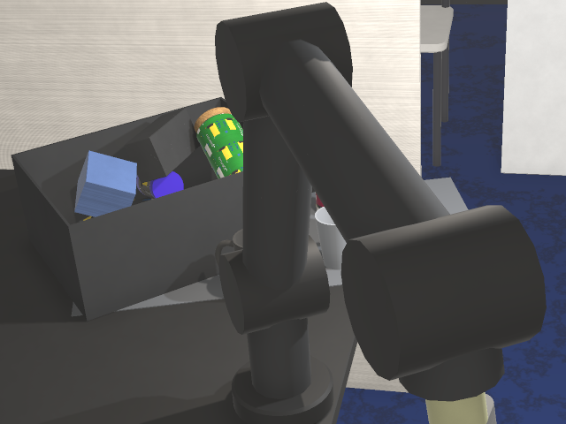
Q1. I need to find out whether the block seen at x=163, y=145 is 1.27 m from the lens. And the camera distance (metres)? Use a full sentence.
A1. The block seen at x=163, y=145 sits 1.72 m from the camera.

